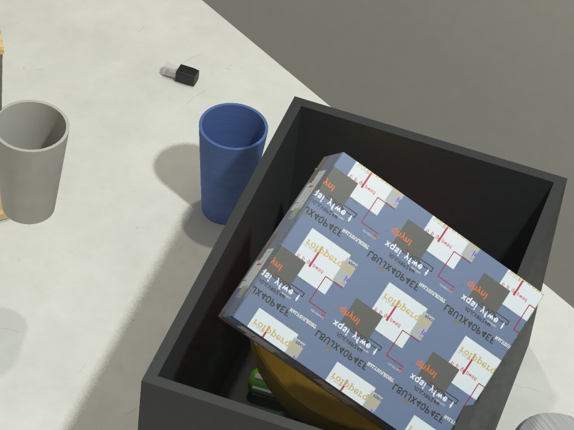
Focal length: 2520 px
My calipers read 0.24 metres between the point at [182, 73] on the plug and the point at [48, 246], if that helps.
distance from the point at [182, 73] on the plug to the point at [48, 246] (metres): 0.24
